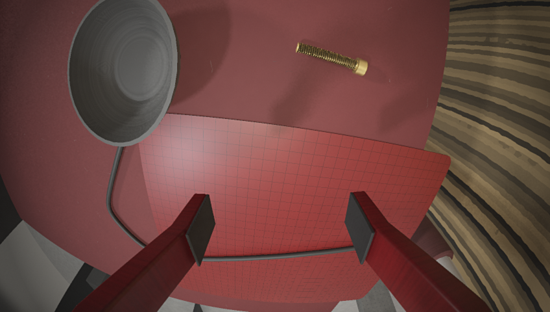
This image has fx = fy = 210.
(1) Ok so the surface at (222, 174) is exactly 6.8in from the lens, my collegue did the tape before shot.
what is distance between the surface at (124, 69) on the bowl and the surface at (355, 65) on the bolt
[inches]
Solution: I get 7.2in.
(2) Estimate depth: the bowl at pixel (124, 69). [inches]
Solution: The depth is 5in.
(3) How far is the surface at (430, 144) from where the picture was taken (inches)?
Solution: It's 18.7in away.
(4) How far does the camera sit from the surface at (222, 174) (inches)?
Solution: It's 6.8in away.
